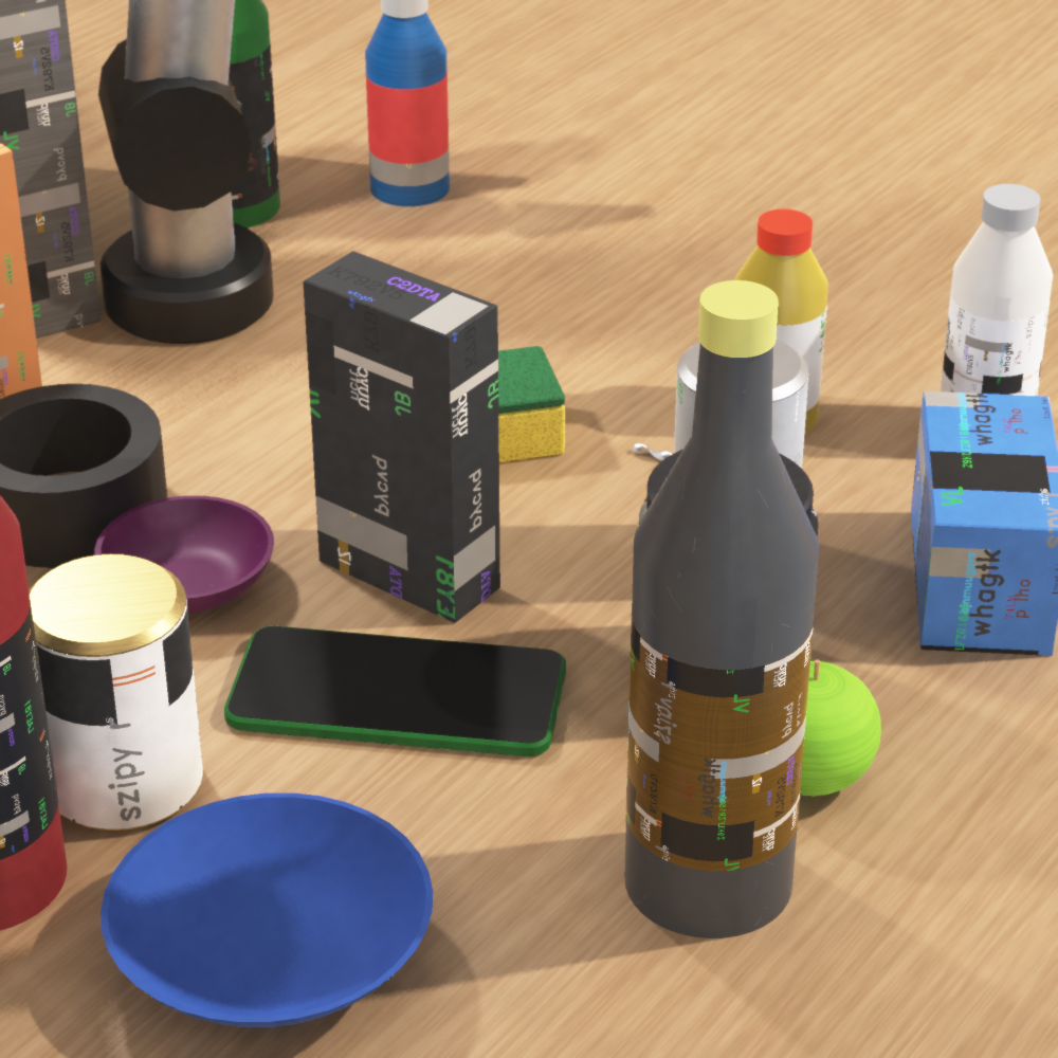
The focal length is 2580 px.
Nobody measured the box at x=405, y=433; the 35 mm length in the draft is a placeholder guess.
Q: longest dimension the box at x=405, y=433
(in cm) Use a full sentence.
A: The true length of the box at x=405, y=433, not its pixel size, is 17.6 centimetres.
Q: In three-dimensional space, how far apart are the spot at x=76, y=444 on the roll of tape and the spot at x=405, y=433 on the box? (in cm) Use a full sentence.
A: Measured point to point, the spot at x=76, y=444 on the roll of tape and the spot at x=405, y=433 on the box are 24.3 centimetres apart.
